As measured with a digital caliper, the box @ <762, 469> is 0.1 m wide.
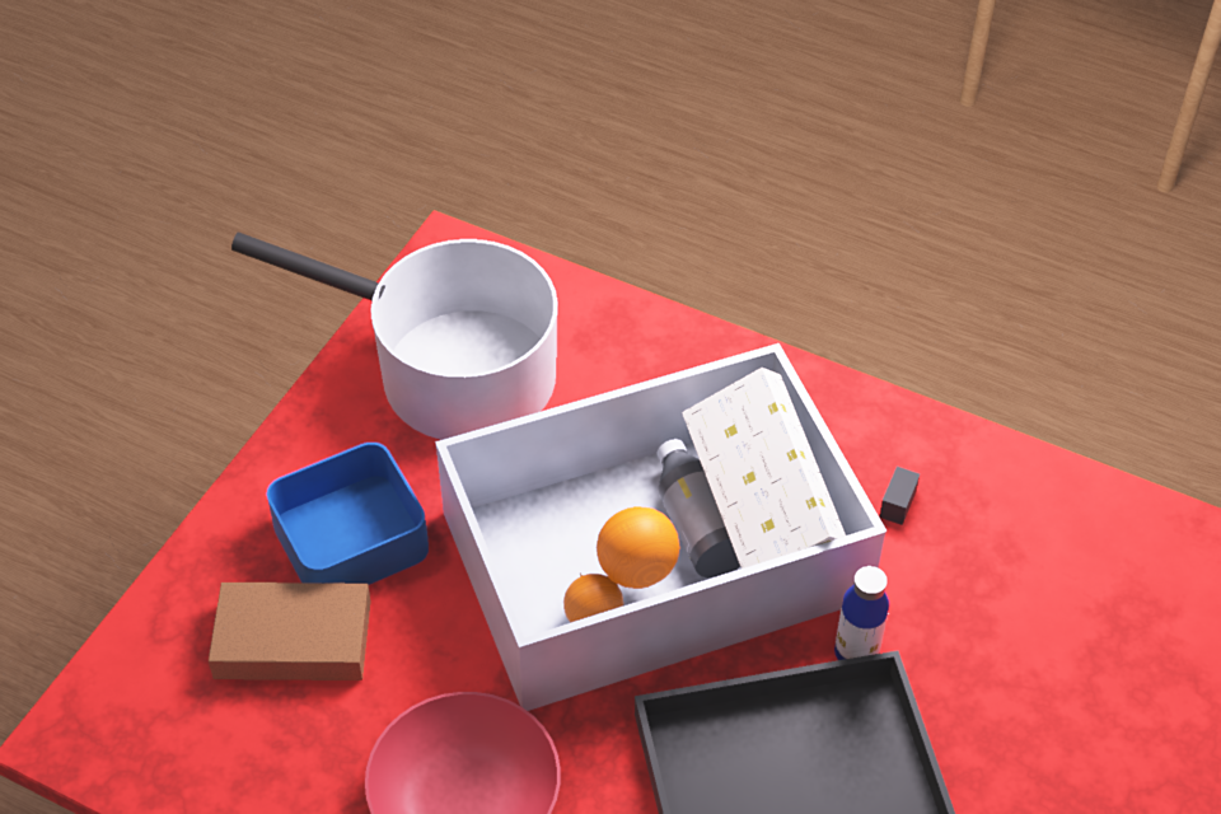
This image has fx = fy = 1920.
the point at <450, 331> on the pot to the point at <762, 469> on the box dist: 0.44 m
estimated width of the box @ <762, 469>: 0.1 m
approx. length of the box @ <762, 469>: 0.17 m
